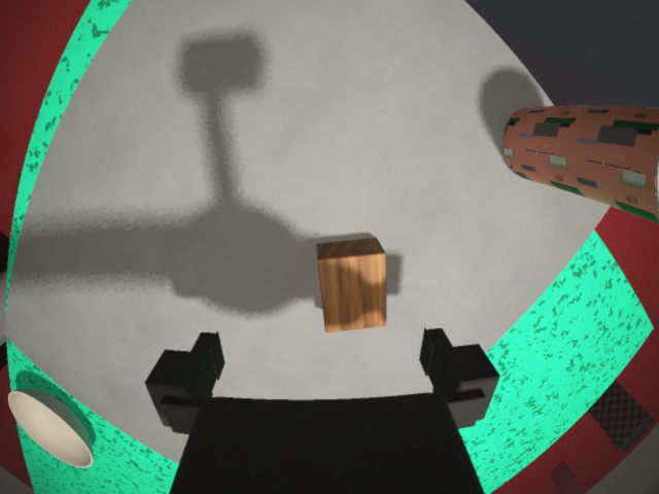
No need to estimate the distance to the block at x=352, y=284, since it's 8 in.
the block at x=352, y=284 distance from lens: 8 in
